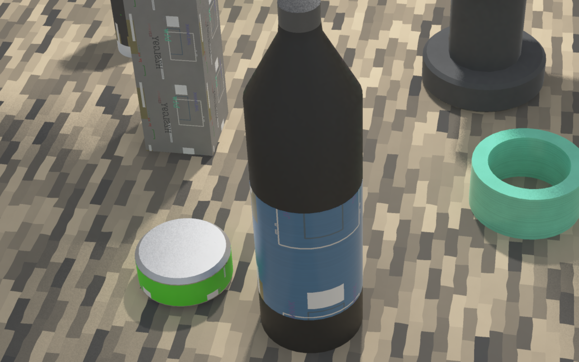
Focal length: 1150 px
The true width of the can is 83 millimetres.
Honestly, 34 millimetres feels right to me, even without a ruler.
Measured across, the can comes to 83 millimetres.
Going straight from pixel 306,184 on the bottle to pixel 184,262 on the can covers 200 millimetres.
